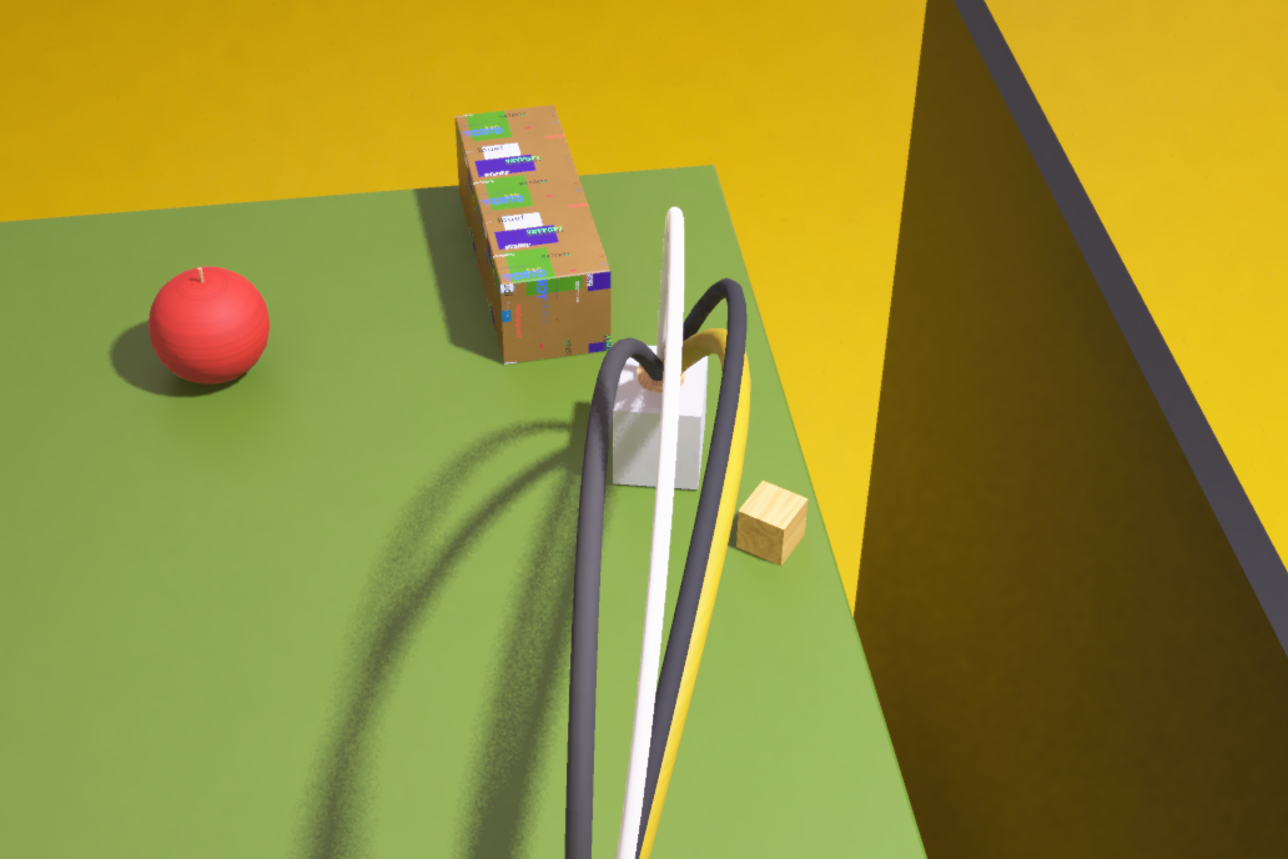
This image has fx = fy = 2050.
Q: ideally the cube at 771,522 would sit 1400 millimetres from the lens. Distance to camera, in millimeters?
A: Looks like 1146 millimetres.
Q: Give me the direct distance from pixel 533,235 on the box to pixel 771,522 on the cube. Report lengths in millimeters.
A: Roughly 263 millimetres.
